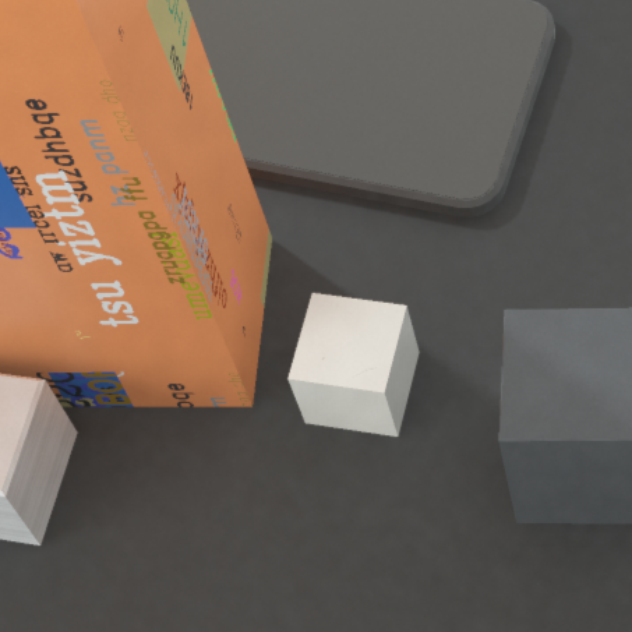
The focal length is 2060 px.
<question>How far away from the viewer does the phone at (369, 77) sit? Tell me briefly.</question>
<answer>That's 60.5 centimeters.</answer>
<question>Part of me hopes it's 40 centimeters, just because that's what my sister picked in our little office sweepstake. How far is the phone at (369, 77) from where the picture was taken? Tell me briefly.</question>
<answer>60.5 centimeters from the camera.</answer>
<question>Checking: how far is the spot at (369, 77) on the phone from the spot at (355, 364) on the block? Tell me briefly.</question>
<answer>Approximately 10.7 centimeters.</answer>
